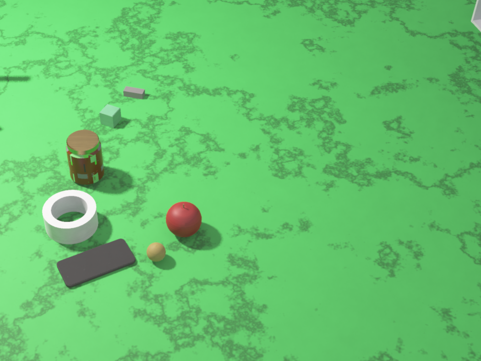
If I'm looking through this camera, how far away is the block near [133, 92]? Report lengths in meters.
roughly 1.93 metres

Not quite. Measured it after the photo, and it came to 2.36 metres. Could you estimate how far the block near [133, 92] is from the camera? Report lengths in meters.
2.36 metres

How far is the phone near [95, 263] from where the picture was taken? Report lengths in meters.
roughly 1.88 metres

